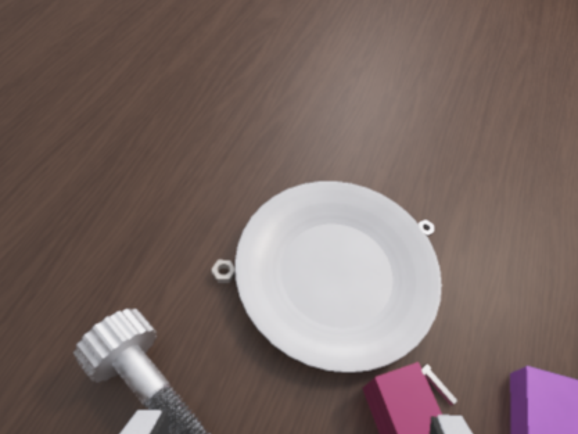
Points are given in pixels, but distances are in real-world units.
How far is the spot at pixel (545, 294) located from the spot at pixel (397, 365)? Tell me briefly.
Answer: About 0.16 metres.
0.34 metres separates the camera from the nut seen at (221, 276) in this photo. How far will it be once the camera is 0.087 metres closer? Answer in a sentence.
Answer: Going by the figure you gave, it's 0.253 metres.
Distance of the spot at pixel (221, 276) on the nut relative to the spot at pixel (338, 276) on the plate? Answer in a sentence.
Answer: I get 0.096 metres.
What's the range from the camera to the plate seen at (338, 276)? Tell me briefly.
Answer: Depth: 0.354 metres.
